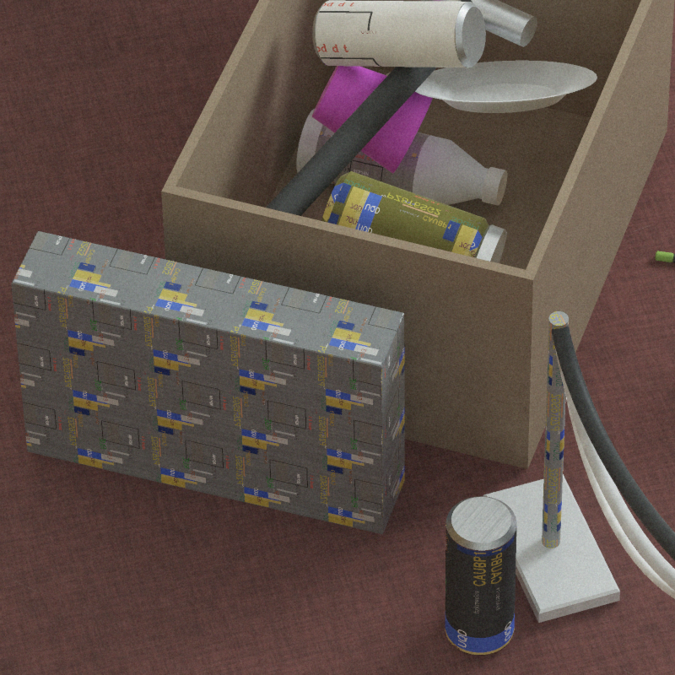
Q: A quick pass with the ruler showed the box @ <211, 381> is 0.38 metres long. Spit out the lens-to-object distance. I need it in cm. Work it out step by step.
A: True size ~ 38.0 cm (your figure)
Endpoints: (17, 339), (404, 426)
Size in pixels = sqrt((404 - 17)**2 + (426 - 339)**2) = 397 px
Focal length ~ 4560 px
Depth = focal length * true size / size in pixels = 4560 * 38.0 / 397 = 436.5 cm
